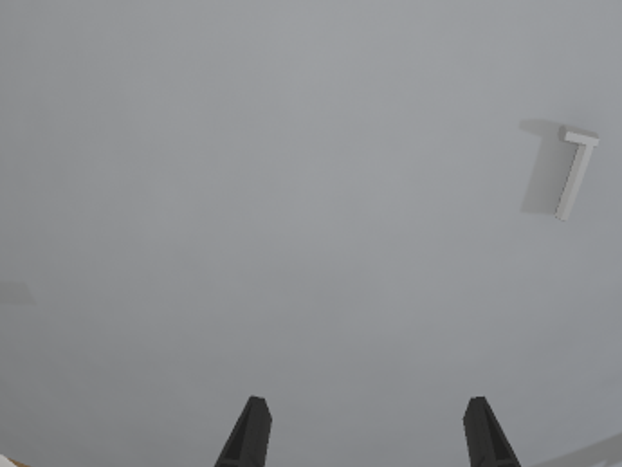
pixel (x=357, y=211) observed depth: 6 inches
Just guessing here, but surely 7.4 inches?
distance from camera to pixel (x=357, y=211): 6 inches
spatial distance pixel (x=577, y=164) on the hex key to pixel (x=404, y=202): 2.9 inches
